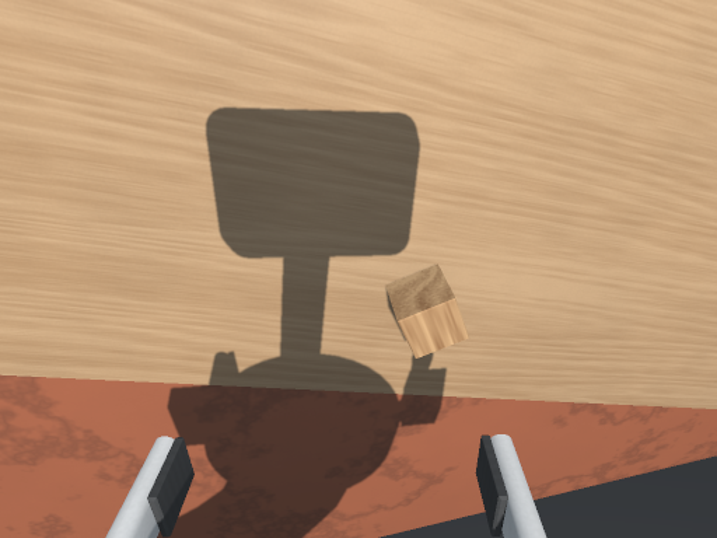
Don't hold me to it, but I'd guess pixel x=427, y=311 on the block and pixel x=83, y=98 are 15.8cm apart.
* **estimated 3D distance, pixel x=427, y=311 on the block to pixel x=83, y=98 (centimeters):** 11.6
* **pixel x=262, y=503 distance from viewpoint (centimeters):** 24
